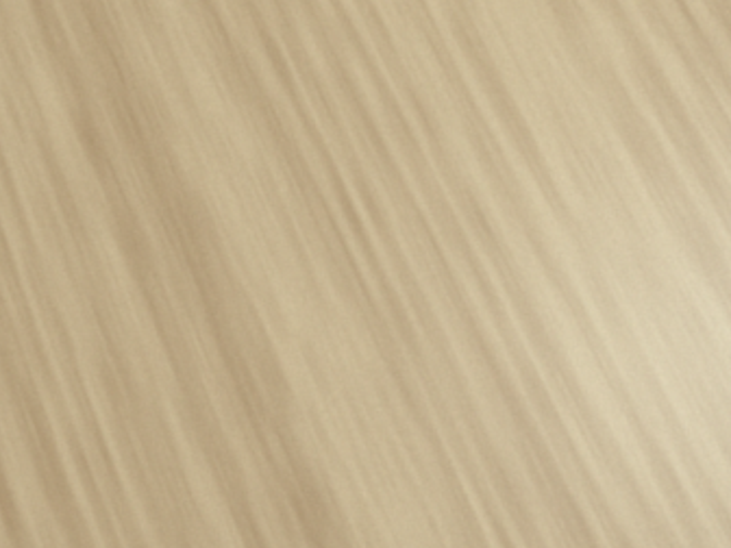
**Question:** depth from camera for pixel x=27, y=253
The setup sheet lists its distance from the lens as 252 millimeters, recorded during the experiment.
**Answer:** 252 millimeters

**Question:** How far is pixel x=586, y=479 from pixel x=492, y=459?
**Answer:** 20 millimeters

